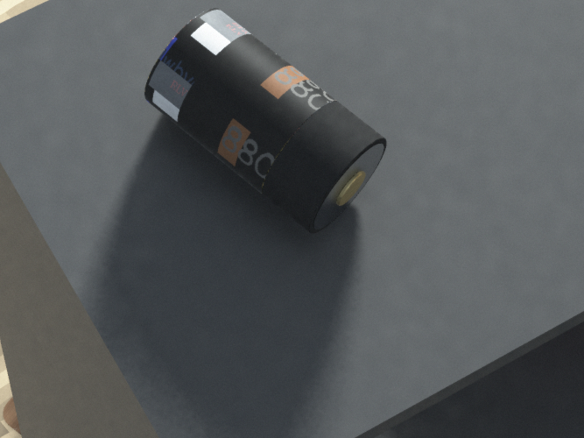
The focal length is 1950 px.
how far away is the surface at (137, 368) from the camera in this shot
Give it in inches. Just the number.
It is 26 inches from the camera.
26
